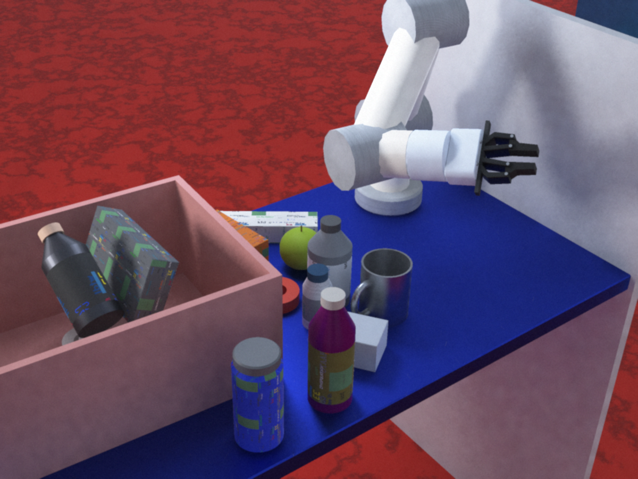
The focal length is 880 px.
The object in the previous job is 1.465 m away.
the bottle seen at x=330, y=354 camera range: 1.082 m
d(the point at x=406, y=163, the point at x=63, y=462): 0.606 m
